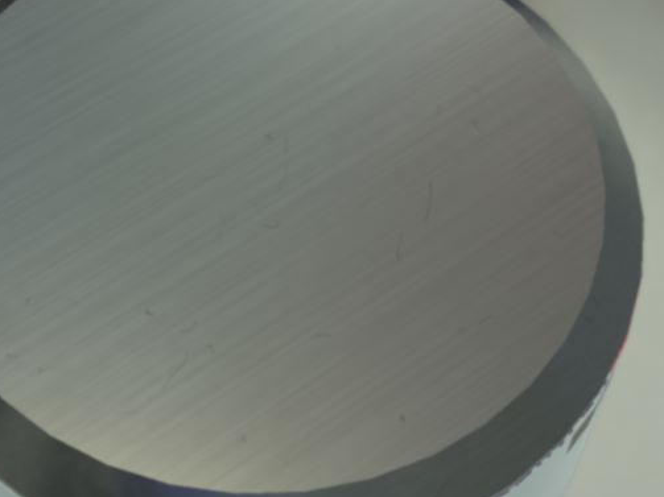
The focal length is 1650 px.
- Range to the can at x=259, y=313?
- 132 mm
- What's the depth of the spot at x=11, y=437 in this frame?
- 128 mm
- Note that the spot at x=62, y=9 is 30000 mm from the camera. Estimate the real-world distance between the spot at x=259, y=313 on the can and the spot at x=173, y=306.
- 7 mm
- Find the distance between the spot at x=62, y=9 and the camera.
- Roughly 148 mm. The 30000 mm figure must have the wrong number or unit.
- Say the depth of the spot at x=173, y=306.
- 132 mm
